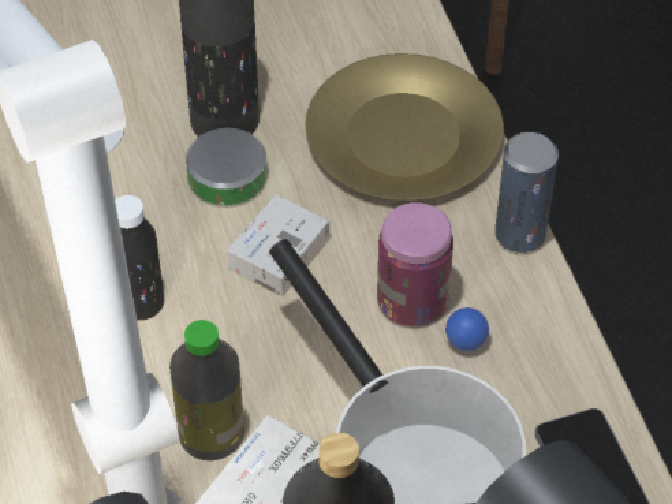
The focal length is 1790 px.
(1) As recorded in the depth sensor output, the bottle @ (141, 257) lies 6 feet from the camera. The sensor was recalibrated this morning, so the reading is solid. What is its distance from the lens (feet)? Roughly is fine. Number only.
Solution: 6
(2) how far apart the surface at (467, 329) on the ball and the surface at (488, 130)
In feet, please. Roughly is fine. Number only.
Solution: 1
